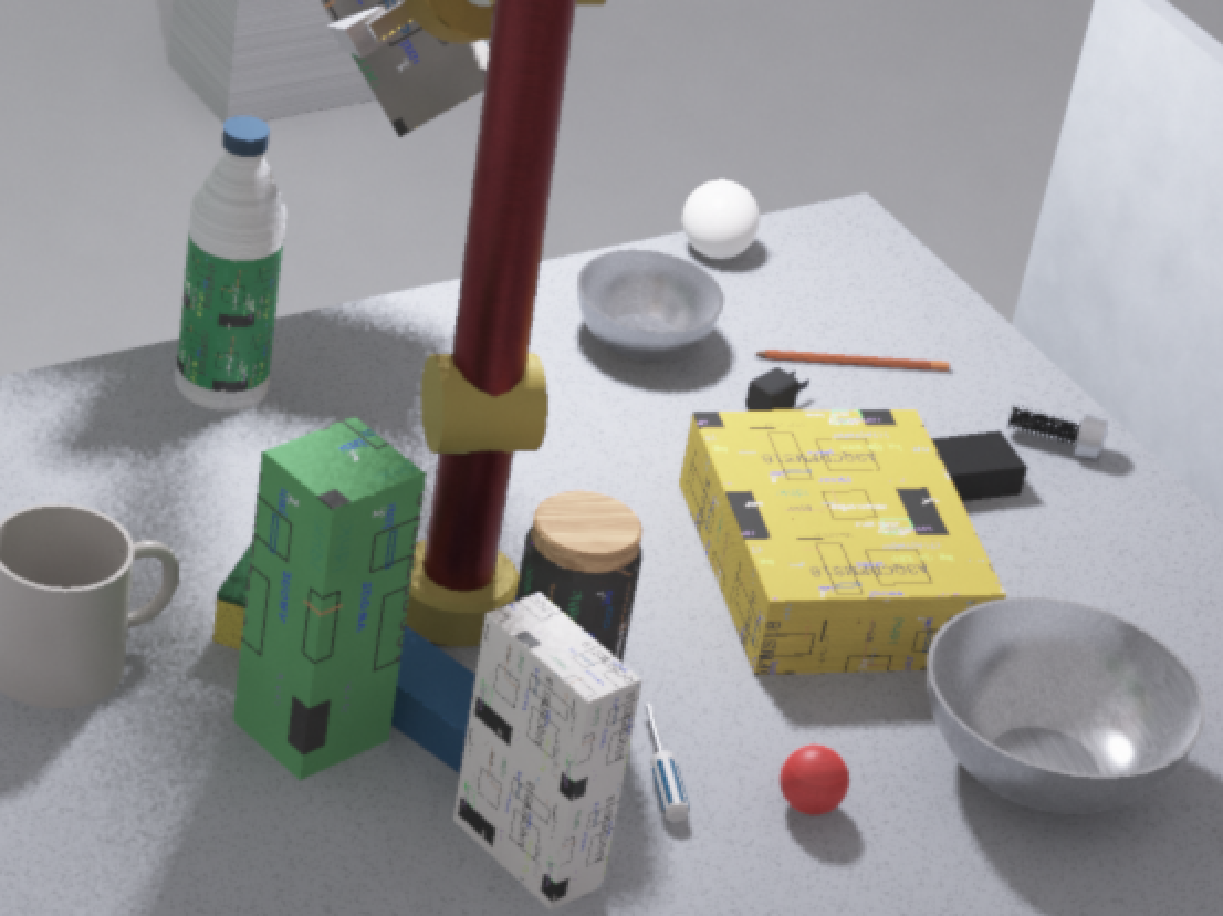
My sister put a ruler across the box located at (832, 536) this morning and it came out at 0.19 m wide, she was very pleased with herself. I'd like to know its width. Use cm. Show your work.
Real size = 19.0 cm (given)
There's nothing to calculate: the width is 19.0 cm.
